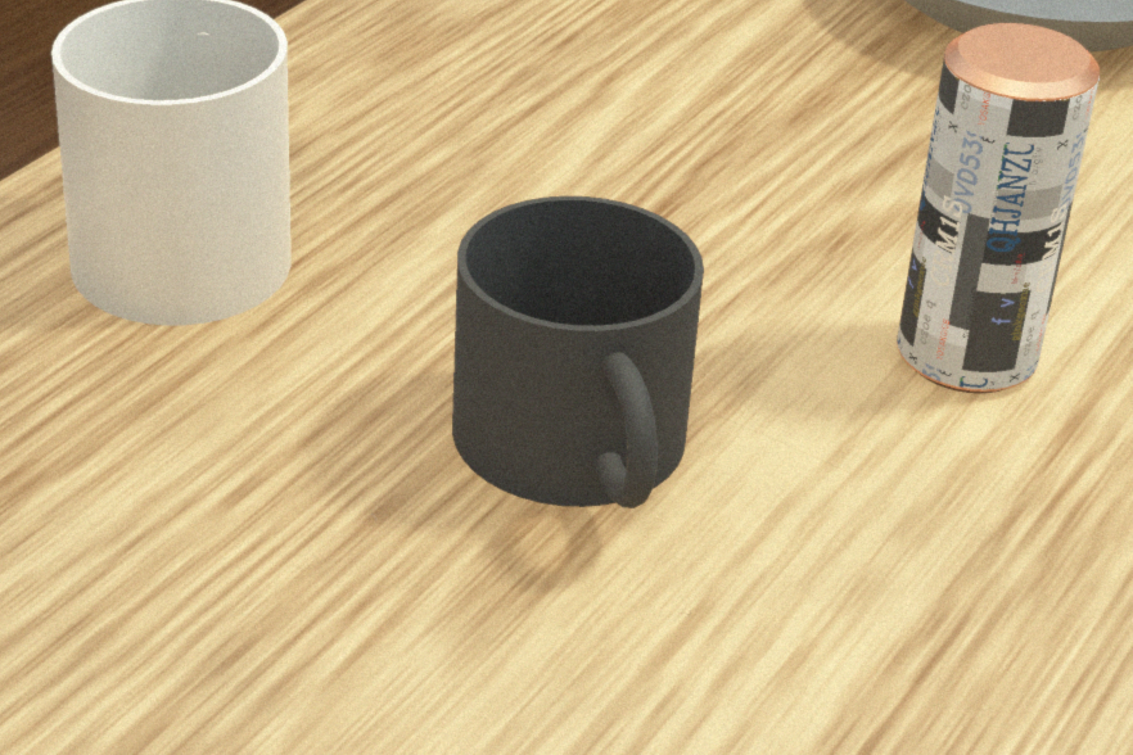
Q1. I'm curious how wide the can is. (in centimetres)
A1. 5.2

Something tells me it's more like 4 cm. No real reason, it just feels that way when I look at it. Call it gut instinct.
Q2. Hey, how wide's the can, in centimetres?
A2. 5.2

